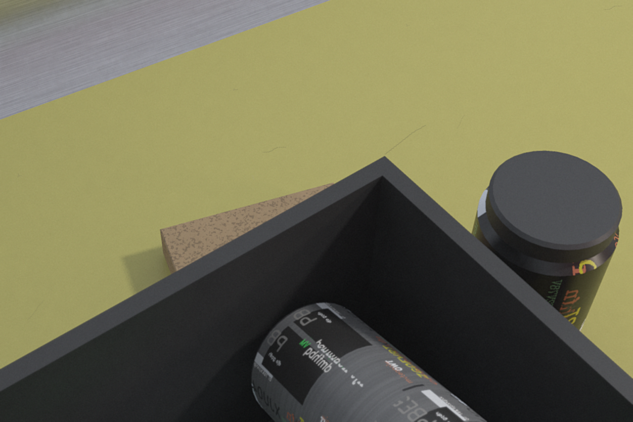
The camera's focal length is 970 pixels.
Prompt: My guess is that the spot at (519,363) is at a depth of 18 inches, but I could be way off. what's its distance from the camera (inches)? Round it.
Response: 17 inches.

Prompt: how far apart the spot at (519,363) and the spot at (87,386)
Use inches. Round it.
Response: 8 inches.

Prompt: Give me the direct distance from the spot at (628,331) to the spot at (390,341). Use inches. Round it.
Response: 7 inches.

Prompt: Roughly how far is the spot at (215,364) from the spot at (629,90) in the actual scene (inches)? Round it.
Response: 18 inches.

